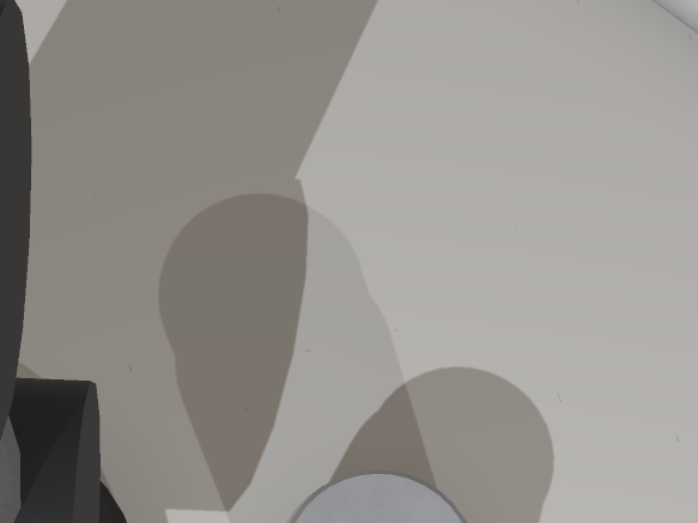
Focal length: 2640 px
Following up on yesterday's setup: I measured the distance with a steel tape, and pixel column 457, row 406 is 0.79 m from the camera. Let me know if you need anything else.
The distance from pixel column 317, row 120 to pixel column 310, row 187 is 0.02 m.
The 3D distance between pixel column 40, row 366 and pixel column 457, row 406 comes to 0.13 m.
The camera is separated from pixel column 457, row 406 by 0.79 m.
